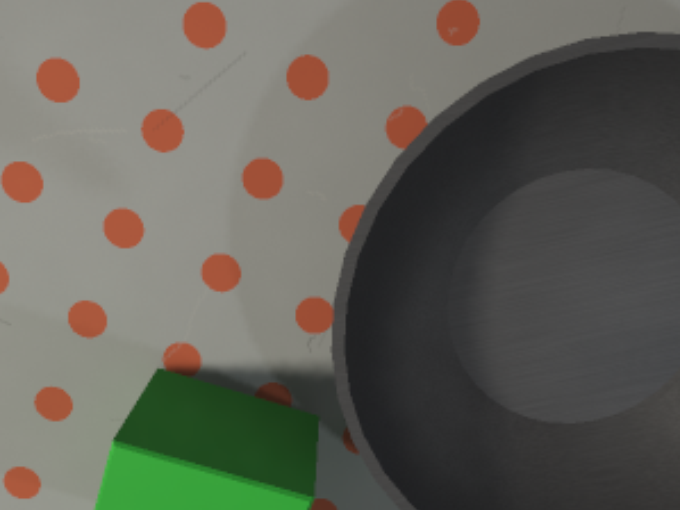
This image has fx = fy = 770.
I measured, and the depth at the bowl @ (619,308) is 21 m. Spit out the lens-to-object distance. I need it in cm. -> I think there's been a mix-up: it looks like 20.7 centimetres, not 21 m.
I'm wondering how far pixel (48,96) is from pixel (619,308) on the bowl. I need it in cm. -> I'd say 15.8 centimetres.
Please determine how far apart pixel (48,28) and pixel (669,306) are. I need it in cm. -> I get 17.4 centimetres.
